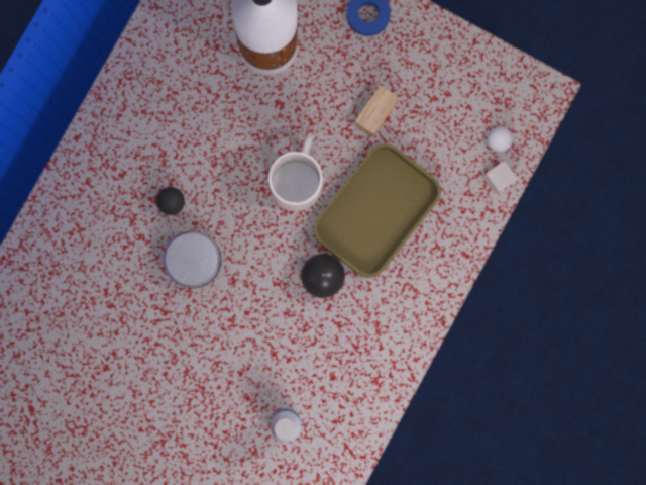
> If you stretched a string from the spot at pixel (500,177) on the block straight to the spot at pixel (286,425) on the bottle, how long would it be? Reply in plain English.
roughly 0.49 meters
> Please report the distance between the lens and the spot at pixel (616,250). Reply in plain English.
2.65 meters, roughly.
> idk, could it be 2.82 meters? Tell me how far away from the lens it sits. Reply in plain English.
The depth is 2.65 meters.
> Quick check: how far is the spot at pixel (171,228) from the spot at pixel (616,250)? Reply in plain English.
My estimate is 1.19 meters.
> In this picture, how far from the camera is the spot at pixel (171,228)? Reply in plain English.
Roughly 1.84 meters.
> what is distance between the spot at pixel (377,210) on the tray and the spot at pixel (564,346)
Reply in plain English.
Roughly 0.95 meters in a straight line.
